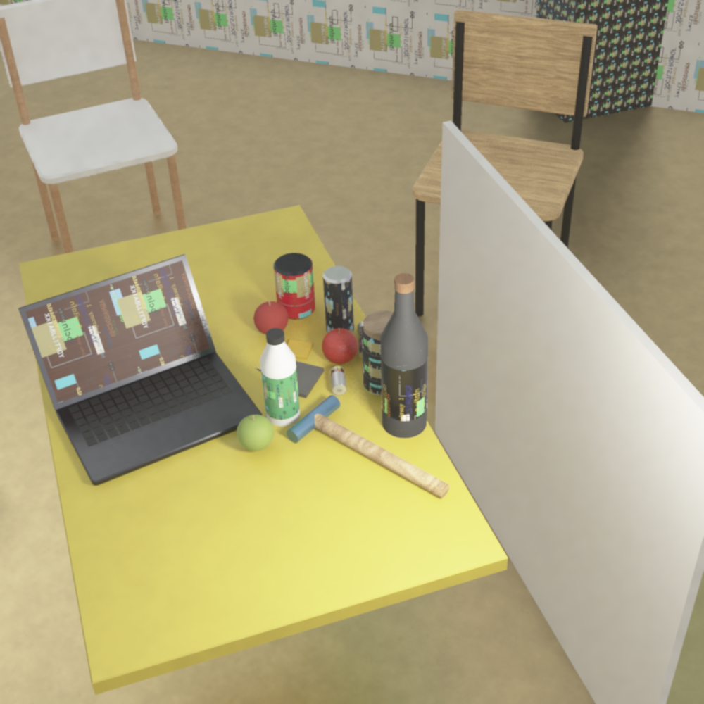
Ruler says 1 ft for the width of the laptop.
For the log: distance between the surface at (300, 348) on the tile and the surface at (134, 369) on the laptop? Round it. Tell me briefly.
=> 1 ft
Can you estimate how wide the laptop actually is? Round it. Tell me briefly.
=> 1 ft wide.
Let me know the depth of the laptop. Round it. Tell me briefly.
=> The depth is 6 ft.
